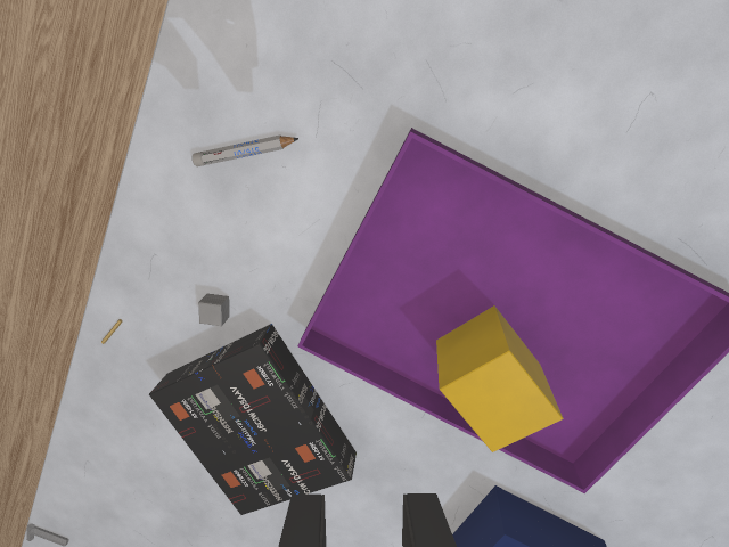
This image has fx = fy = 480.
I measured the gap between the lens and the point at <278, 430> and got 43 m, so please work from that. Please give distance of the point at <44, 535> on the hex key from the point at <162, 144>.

roughly 53.6 cm

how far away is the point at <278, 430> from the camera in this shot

Roughly 43.1 cm. The 43 m figure must have the wrong number or unit.

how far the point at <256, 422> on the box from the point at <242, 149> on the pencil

The distance is about 24.2 cm.

